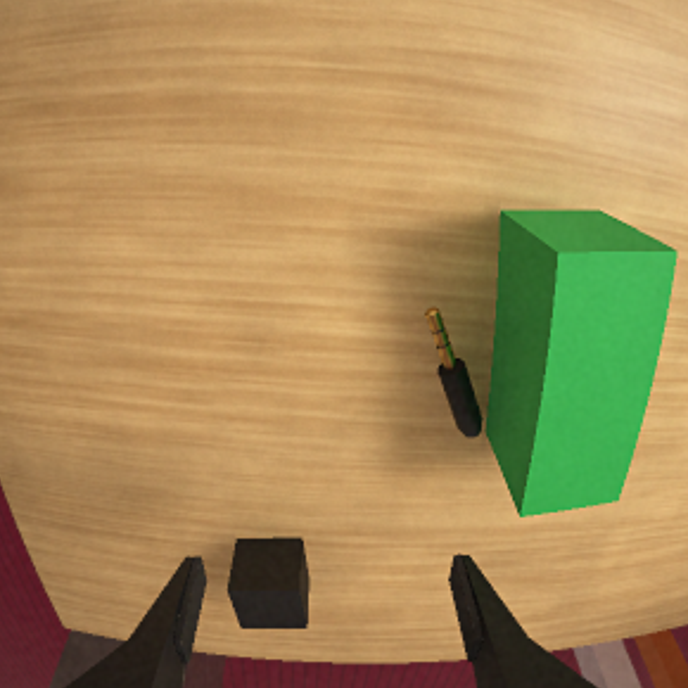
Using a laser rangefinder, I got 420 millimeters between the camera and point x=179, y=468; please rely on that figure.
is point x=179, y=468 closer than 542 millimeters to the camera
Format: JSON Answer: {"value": true}
